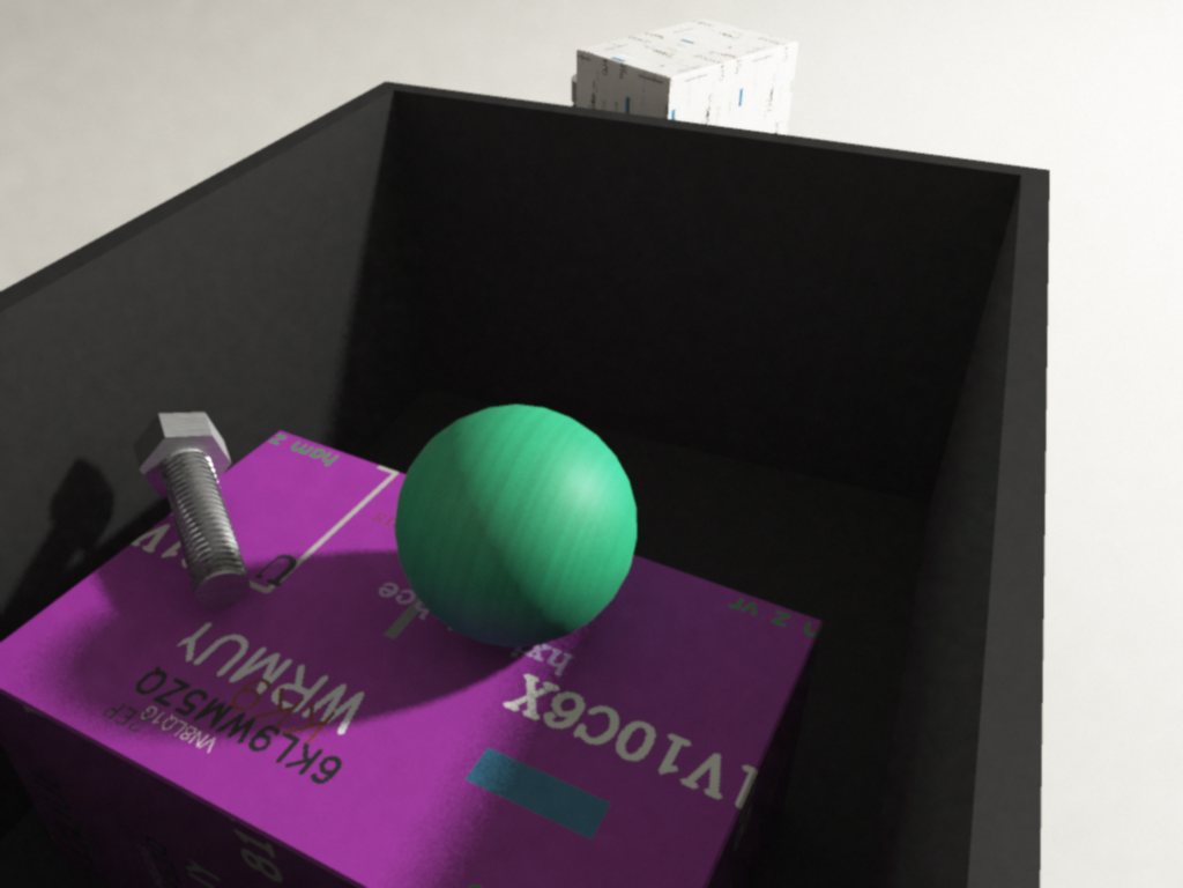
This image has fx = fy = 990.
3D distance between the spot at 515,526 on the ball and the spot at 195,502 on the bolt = 4.8 in.
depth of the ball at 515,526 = 9.6 in.
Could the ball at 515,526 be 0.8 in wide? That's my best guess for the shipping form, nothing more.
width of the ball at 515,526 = 2.5 in.
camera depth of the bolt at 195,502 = 12.1 in.
